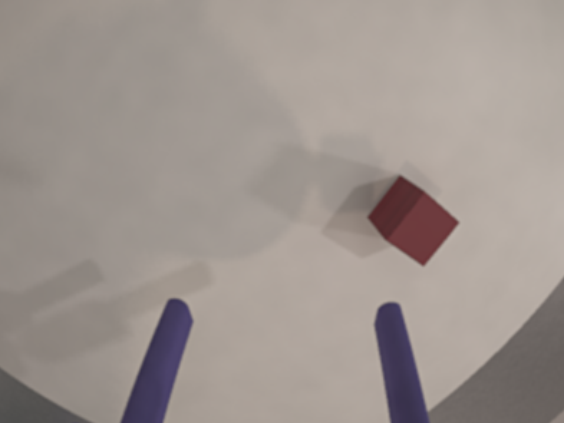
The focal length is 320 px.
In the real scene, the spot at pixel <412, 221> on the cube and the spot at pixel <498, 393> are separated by 264.9 cm, point to point.
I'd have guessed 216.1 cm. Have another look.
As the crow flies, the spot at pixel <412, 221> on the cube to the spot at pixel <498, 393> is 264.9 cm.
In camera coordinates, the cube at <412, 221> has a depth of 16.4 cm.
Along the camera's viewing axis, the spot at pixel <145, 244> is 19.6 cm out.
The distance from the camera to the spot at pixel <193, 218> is 19.2 cm.
